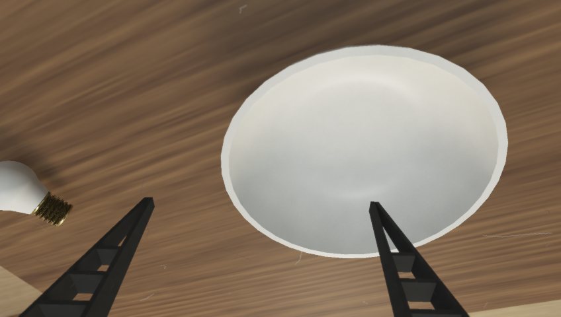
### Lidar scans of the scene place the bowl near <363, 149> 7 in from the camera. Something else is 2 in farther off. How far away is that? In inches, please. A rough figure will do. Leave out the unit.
9

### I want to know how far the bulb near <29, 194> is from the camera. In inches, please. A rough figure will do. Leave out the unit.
8

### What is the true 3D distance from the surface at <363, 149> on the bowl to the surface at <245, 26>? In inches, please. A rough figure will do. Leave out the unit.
3

